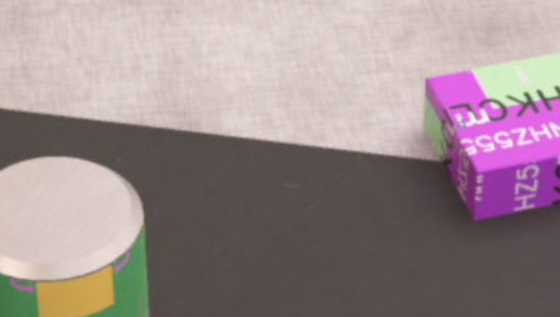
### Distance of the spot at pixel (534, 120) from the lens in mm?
1021 millimeters

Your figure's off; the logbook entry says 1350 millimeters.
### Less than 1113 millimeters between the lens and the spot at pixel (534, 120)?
no

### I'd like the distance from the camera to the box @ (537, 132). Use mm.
1342 millimeters

